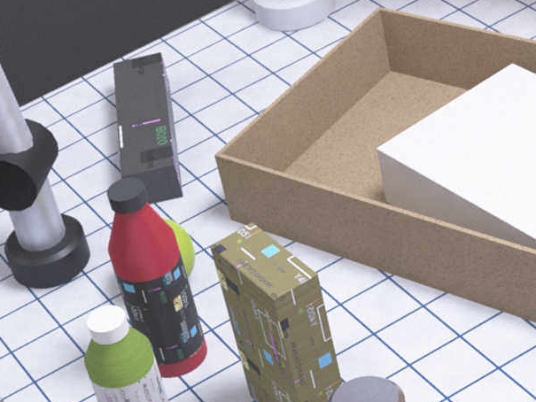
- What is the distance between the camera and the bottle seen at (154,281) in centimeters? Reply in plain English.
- The z-distance from the camera to the bottle seen at (154,281) is 131 cm.
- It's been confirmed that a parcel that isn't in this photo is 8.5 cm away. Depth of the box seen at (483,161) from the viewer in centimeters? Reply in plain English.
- The camera sees the box seen at (483,161) at a depth of 140 cm.
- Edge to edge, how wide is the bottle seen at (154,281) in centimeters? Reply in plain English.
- The physical width of the bottle seen at (154,281) comes out to 5 cm.
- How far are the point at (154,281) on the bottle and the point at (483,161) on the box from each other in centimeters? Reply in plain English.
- Taking depth into account, the point at (154,281) on the bottle and the point at (483,161) on the box are 31 cm apart.
